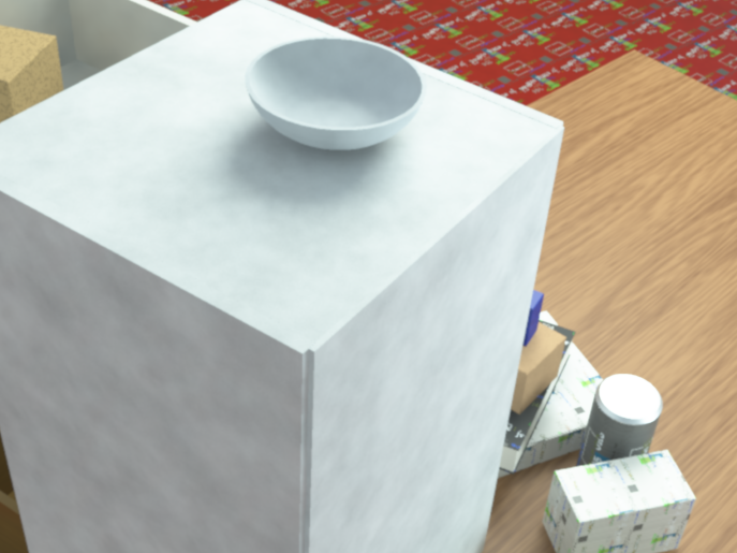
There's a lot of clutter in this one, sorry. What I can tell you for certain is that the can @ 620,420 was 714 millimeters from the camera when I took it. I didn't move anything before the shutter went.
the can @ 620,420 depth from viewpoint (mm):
714
